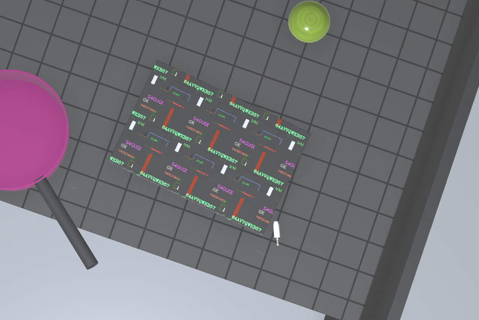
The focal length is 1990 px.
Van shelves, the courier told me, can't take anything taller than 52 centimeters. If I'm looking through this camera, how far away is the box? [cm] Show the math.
True size ≈ 28.8 cm
Edges: (132, 110), (286, 184)
Size in the image = √((286 - 132)² + (184 - 110)²) = 171 px
Distance = focal length × true size / size in the image = 1990 × 28.8 / 171 = 335.2 cm
